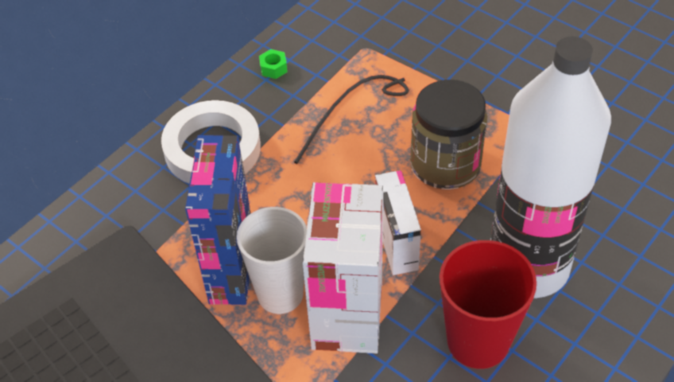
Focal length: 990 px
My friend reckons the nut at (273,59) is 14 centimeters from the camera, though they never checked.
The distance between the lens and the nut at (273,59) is 125 centimeters.
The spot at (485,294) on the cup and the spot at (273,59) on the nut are 44 centimeters apart.
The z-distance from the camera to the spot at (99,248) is 107 centimeters.
